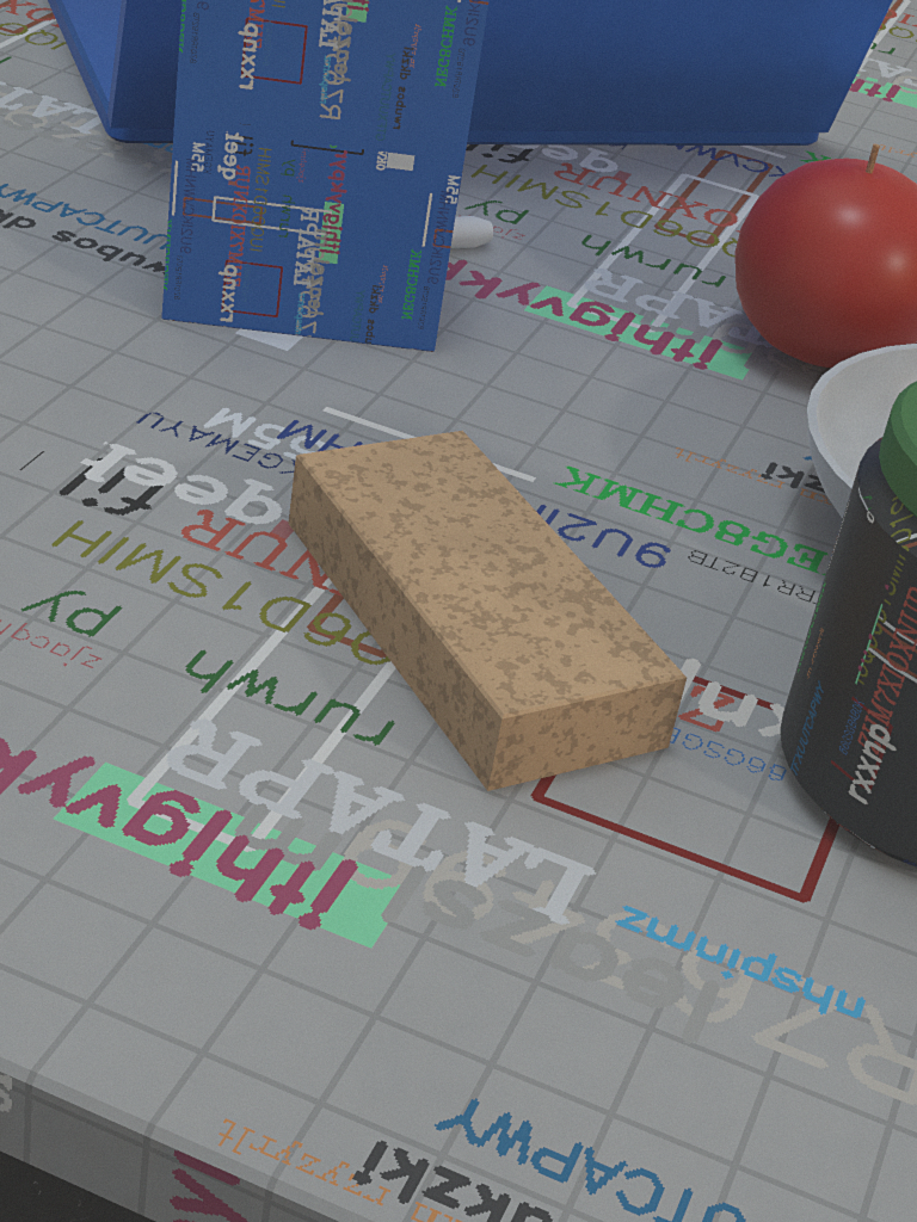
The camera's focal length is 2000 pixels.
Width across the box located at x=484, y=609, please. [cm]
The box located at x=484, y=609 measures 6.2 cm across.

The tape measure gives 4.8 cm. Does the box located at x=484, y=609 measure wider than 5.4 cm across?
No.

